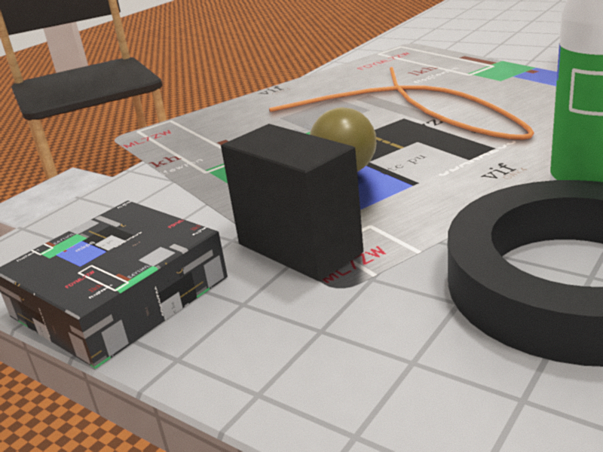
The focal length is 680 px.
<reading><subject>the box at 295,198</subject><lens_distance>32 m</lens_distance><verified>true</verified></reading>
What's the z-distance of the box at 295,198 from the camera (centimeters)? Roughly 31.7 centimeters. The 32 m figure must have the wrong number or unit.
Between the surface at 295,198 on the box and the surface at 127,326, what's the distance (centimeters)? 9.5 centimeters
